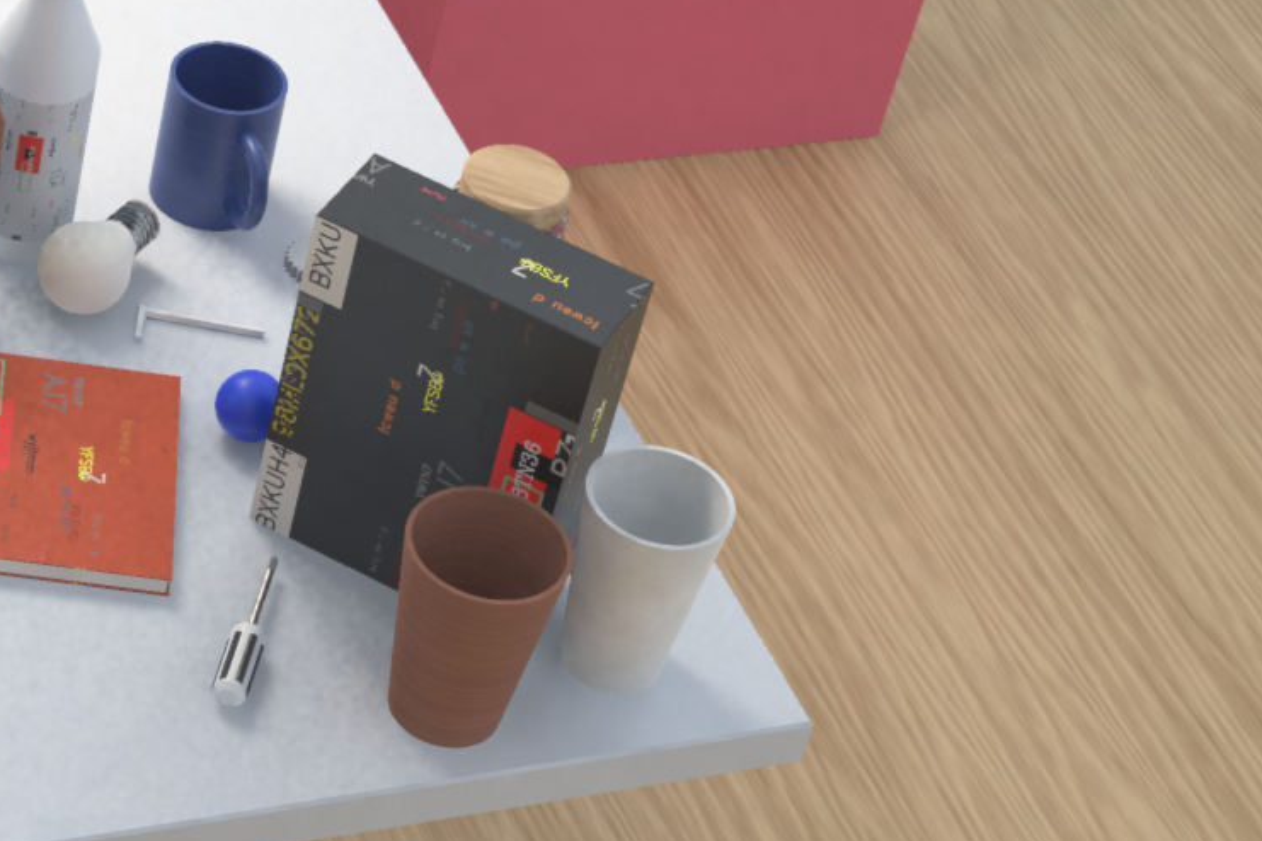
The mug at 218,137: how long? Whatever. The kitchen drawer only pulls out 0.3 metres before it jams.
0.11 metres
